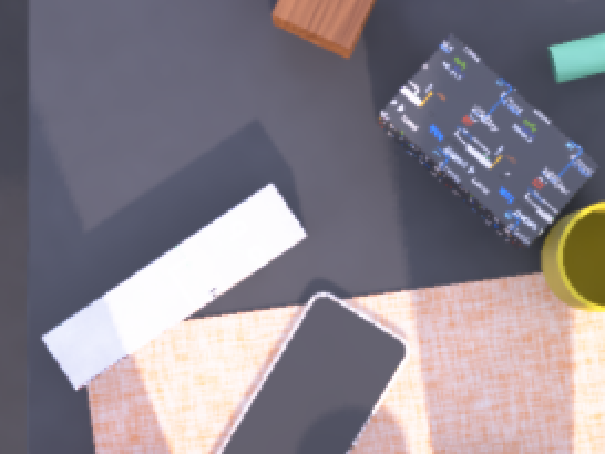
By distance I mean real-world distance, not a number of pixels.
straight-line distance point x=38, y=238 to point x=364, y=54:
0.8 ft
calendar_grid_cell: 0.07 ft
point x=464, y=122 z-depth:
4.6 ft
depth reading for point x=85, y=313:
4.7 ft
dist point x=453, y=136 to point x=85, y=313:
0.9 ft
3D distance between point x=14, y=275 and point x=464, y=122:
3.1 ft
